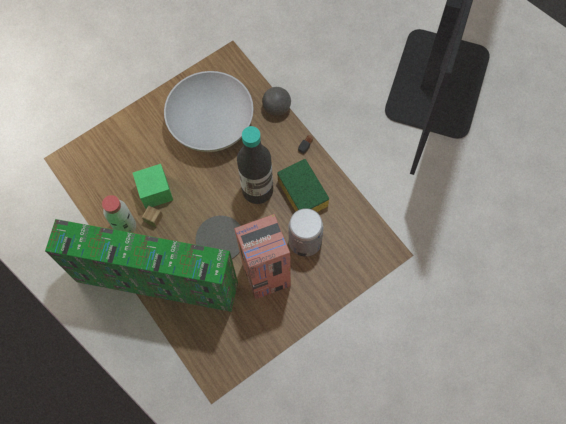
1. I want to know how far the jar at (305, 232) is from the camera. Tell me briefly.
The depth is 4.2 ft.
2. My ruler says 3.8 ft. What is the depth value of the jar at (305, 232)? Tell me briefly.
Depth: 3.8 ft.
